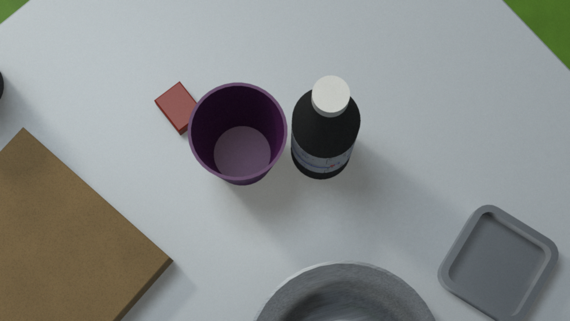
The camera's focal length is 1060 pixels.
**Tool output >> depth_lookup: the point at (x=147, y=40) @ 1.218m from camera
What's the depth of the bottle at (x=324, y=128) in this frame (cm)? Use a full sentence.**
The distance between the lens and the bottle at (x=324, y=128) is 99.8 cm.

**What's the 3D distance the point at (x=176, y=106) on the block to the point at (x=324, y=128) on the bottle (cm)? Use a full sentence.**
Taking depth into account, the point at (x=176, y=106) on the block and the point at (x=324, y=128) on the bottle are 24.3 cm apart.

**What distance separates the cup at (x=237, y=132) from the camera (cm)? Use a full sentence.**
The camera sees the cup at (x=237, y=132) at a depth of 119.4 cm.

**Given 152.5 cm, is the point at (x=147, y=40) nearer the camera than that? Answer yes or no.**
yes

